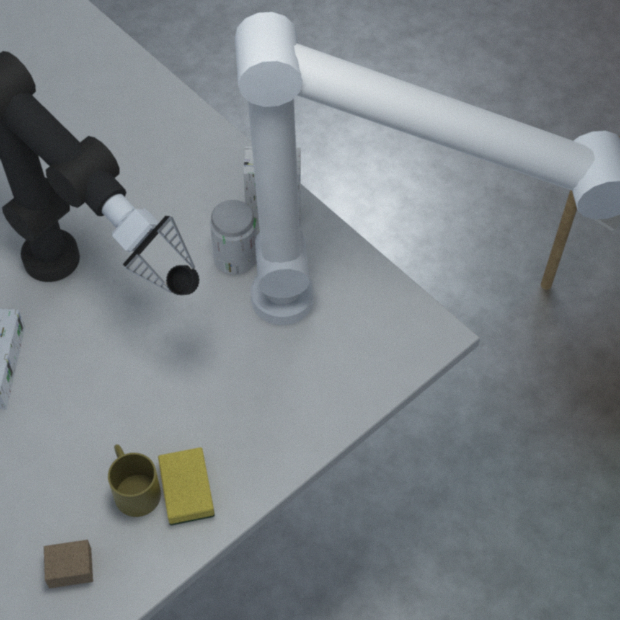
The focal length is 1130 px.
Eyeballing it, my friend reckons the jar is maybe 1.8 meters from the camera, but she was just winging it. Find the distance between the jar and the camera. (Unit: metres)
about 1.98 meters
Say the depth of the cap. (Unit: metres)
about 1.74 meters
